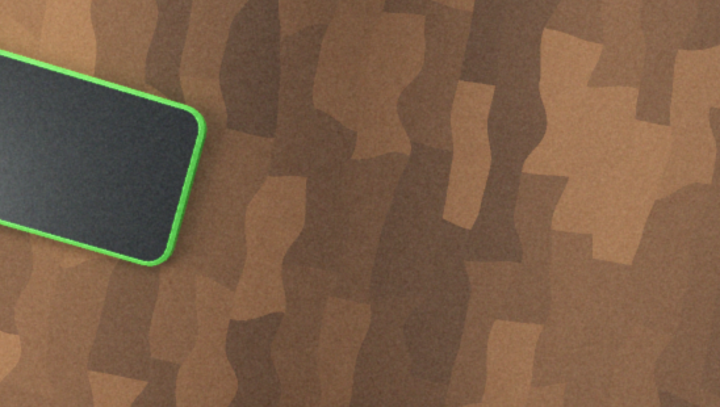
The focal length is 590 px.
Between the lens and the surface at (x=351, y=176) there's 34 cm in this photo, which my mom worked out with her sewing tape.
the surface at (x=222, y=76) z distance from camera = 33.4 cm
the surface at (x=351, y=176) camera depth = 34 cm
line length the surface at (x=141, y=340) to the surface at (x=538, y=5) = 29.5 cm
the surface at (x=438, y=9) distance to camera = 34 cm
